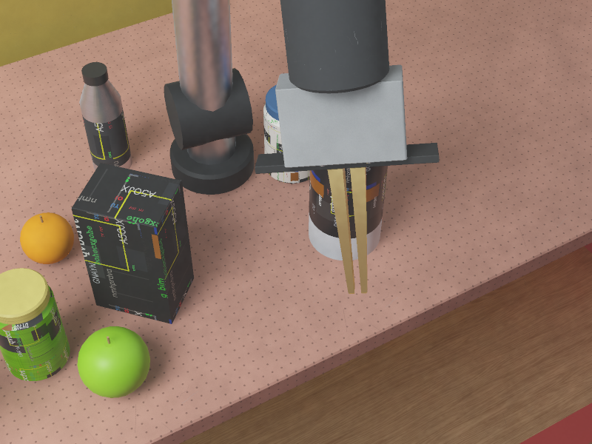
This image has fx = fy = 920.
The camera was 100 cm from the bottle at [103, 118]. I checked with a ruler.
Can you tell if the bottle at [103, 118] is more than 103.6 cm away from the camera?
no
